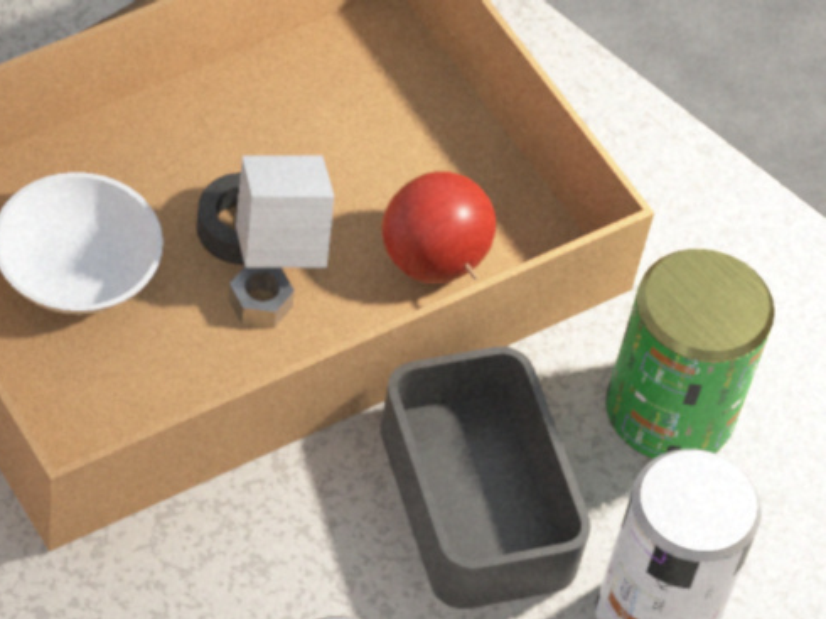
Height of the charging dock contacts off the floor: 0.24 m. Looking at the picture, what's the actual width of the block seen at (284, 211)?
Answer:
0.05 m
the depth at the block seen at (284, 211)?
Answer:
1.69 m
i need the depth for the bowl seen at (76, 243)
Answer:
1.76 m
